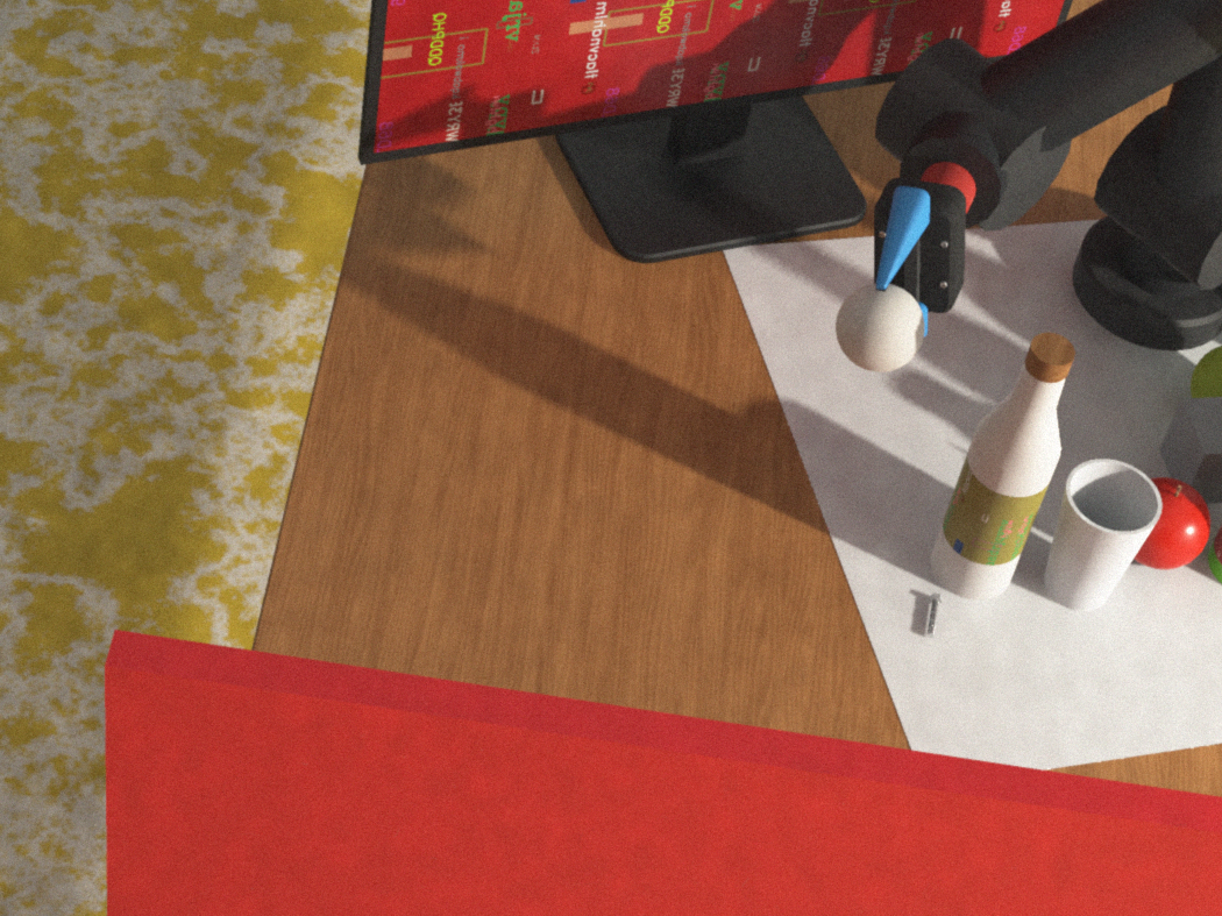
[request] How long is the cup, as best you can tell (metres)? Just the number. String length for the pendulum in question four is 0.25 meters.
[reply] 0.11
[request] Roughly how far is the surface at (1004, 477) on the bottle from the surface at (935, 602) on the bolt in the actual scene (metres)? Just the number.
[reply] 0.13
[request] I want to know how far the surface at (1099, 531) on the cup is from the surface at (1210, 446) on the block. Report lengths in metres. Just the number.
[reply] 0.17
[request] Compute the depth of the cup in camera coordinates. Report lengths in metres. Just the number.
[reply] 1.82
